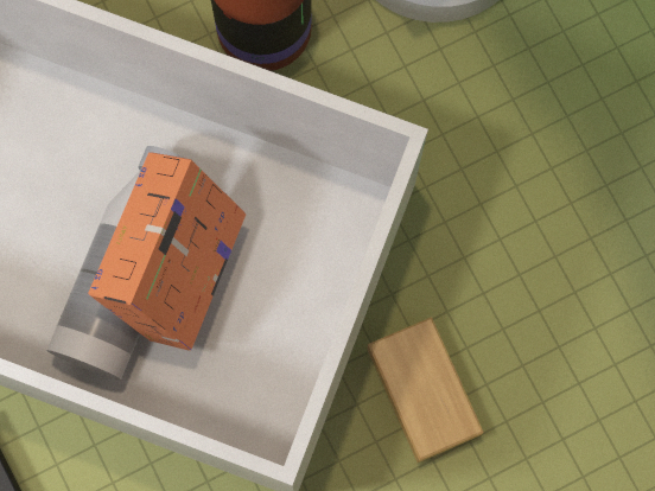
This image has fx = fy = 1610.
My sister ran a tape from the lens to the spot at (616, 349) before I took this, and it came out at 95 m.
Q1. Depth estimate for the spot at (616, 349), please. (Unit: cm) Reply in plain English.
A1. 95 m can't be right. It looks like about 94.8 cm.

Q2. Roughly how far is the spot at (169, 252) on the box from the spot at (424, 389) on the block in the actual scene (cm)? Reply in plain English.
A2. It comes to 16.9 cm.

